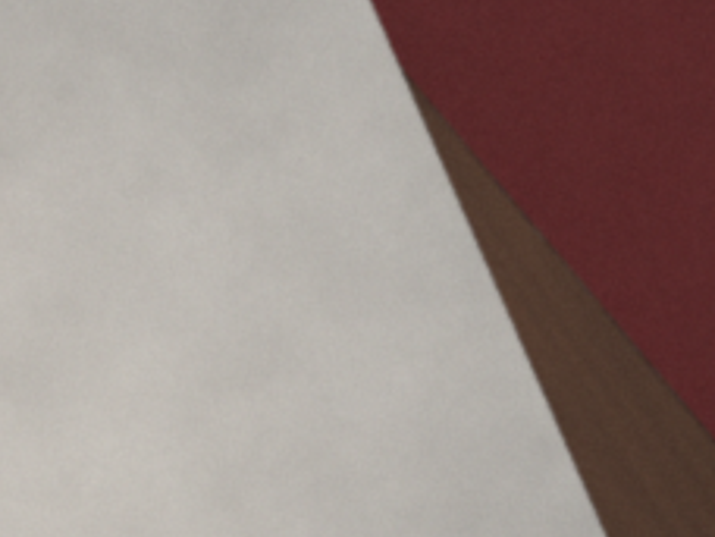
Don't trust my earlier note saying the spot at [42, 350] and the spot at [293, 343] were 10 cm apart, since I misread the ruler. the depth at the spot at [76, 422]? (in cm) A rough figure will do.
35 cm
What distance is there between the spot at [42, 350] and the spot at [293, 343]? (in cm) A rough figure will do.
9 cm
